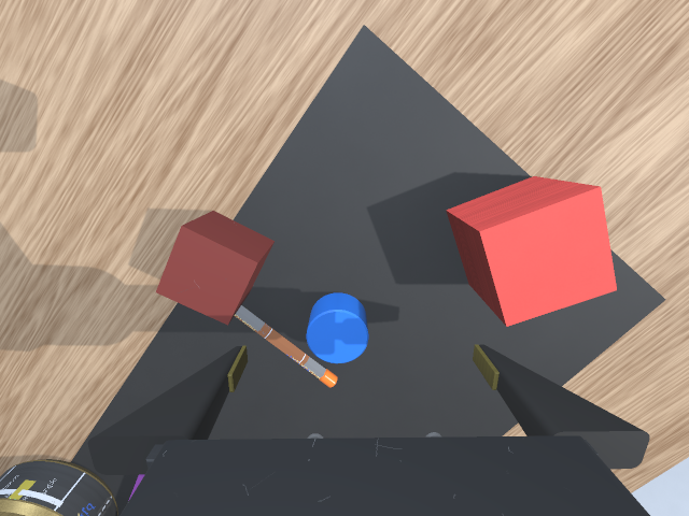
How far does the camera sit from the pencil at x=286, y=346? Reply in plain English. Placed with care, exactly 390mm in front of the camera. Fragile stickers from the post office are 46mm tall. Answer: Depth: 390mm.
